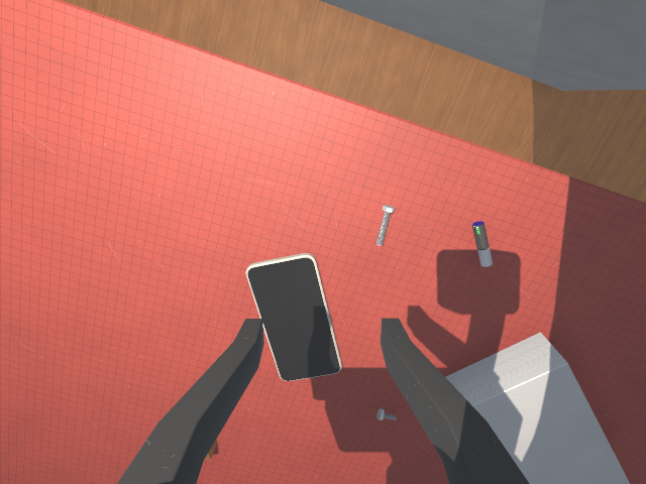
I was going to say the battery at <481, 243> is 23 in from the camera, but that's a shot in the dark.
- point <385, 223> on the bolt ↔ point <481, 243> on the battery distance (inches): 4
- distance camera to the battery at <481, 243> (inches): 14
